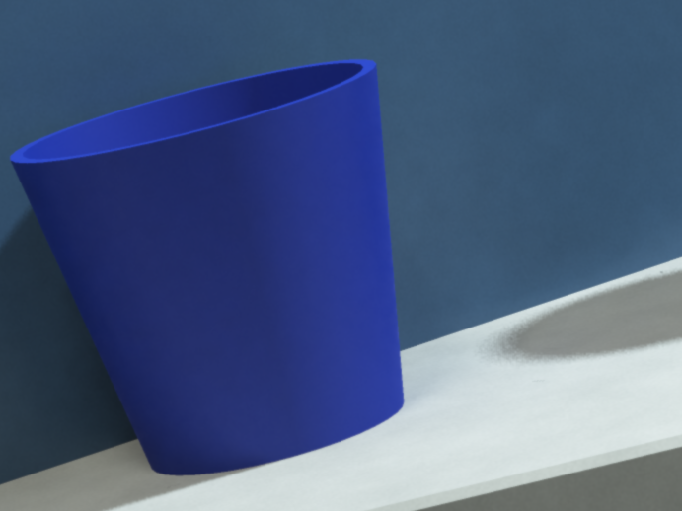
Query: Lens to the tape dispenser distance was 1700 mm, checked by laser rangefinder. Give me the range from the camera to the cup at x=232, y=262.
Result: Approx. 831 mm.
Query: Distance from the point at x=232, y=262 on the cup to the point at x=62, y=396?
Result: Approx. 90 mm.
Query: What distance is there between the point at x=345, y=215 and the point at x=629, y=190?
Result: Approx. 138 mm.
